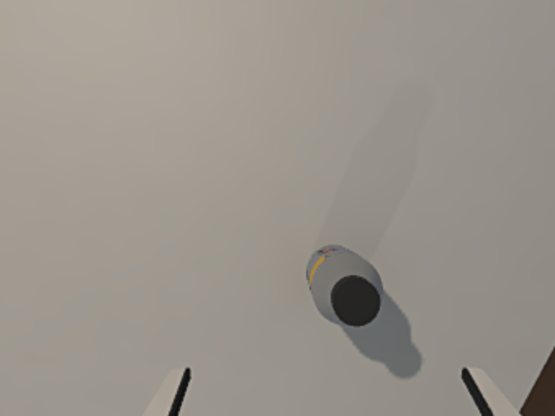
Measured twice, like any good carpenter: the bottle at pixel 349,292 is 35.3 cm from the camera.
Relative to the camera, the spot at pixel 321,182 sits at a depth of 52.3 cm.
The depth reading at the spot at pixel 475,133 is 51.8 cm.
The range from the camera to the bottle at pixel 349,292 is 35.3 cm.
